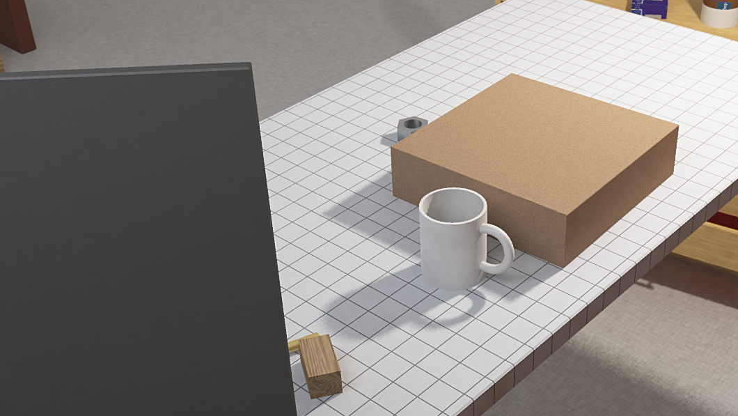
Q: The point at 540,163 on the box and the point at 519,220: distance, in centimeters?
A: approximately 8 cm
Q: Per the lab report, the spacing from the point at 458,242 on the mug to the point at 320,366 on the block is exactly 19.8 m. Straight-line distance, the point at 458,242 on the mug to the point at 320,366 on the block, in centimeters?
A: I think there's been a mix-up: it looks like 19.8 cm, not 19.8 m.
